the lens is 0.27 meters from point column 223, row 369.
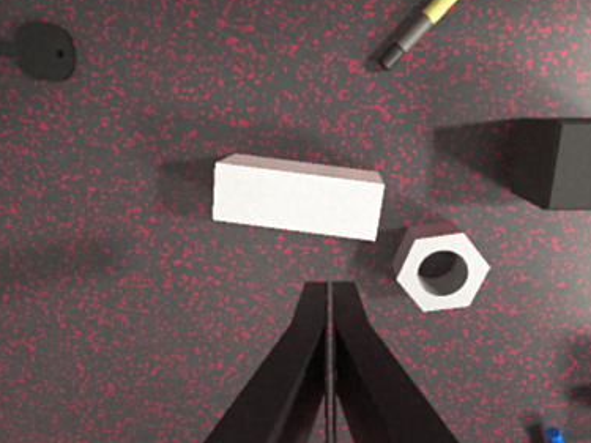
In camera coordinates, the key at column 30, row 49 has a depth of 0.216 meters.
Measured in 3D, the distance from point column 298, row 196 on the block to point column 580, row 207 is 0.133 meters.
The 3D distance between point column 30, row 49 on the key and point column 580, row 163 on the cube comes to 0.284 meters.
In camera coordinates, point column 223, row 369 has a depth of 0.27 meters.
